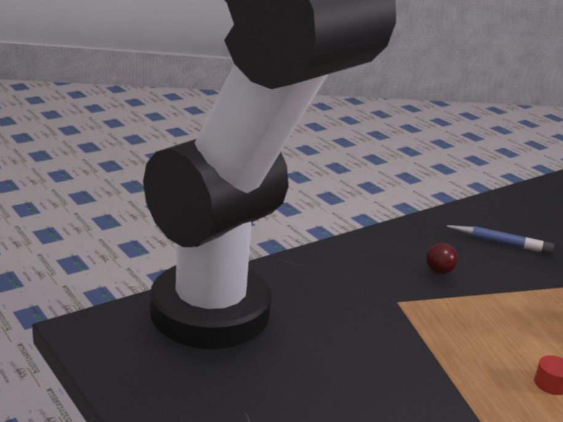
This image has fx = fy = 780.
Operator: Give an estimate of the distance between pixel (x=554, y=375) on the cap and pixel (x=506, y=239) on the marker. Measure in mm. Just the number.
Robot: 313
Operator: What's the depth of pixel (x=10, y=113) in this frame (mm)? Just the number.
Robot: 3086
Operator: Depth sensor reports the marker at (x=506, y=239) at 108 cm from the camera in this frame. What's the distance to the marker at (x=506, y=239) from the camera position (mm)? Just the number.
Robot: 1080
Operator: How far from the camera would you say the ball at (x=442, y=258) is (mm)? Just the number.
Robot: 980
